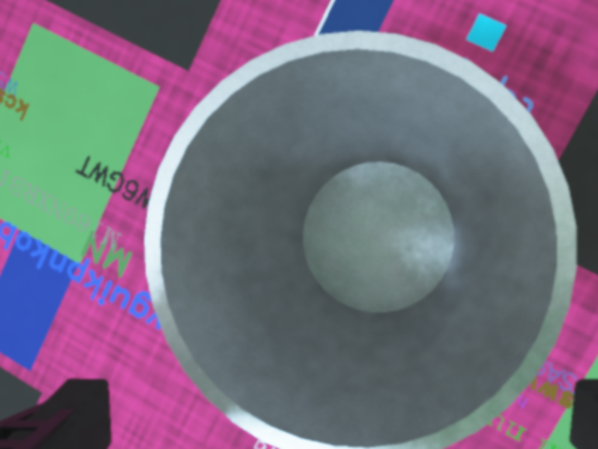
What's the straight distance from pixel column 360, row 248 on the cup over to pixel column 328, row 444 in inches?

3.3

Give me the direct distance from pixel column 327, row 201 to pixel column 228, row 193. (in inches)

2.2

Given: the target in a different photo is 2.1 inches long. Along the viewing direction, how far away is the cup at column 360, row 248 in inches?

6.8

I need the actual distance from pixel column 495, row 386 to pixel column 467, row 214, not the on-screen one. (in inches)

2.5

